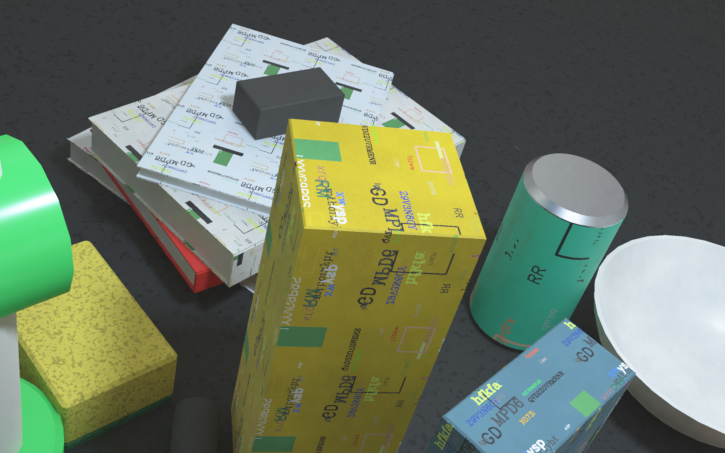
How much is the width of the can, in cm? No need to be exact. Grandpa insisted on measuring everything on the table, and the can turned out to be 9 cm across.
In reality, the can is 9 cm wide.
